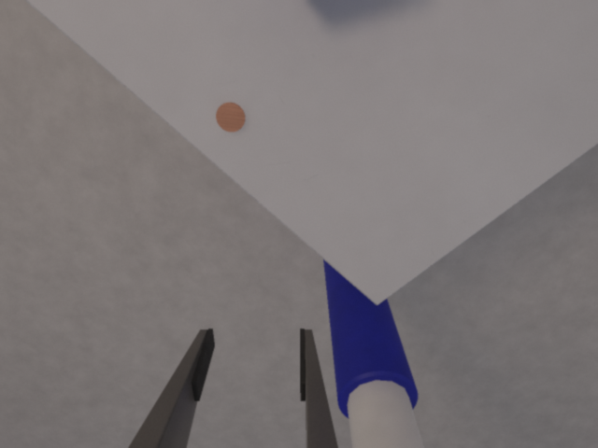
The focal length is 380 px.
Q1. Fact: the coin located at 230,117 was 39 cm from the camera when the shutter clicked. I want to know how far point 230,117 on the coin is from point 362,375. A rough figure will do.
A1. 39 cm

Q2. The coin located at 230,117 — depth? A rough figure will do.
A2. 39 cm

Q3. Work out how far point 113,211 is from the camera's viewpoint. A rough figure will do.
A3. 131 cm

